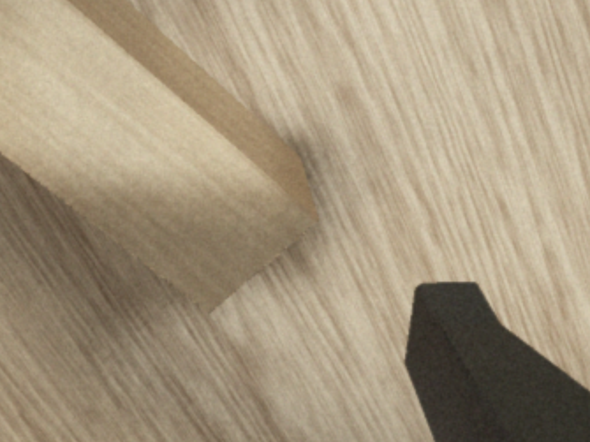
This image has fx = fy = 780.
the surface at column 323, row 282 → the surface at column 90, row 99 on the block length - 9.2 centimetres
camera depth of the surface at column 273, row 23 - 17.6 centimetres
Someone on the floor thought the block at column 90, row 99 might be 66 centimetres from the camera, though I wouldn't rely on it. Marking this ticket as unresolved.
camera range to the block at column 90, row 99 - 14.6 centimetres
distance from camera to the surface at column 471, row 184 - 20.5 centimetres
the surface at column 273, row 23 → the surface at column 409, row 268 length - 7.8 centimetres
